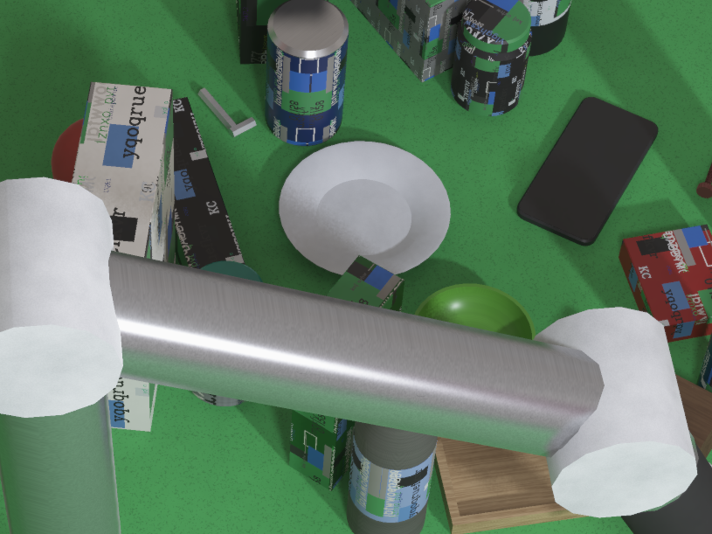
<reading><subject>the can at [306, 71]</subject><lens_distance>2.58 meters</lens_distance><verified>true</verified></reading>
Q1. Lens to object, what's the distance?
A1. 2.58 meters

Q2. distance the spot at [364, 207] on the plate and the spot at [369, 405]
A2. 0.86 meters

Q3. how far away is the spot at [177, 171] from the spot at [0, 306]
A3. 0.98 meters

